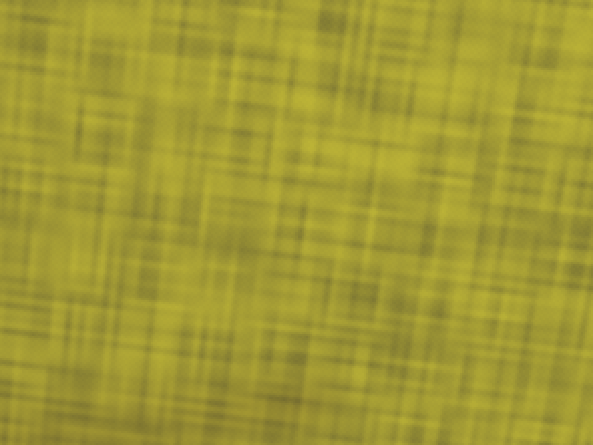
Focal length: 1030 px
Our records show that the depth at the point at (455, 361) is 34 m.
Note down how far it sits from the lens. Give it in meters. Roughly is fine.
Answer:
34 m can't be right. It looks like about 0.26 m.
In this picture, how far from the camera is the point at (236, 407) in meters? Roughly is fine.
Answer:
Depth: 0.27 m.
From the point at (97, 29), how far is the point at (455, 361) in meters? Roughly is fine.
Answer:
It's about 0.12 m.
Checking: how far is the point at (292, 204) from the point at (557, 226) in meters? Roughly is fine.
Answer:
The distance is about 0.07 m.
